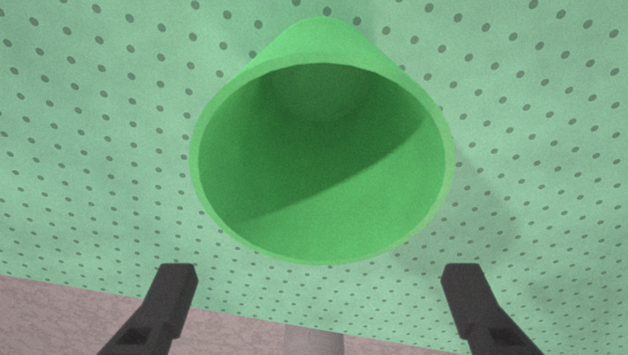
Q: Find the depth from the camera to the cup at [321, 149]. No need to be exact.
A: 19 centimetres
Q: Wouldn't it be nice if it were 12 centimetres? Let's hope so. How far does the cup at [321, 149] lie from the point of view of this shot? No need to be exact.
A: 19 centimetres
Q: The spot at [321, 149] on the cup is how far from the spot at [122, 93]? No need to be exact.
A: 12 centimetres
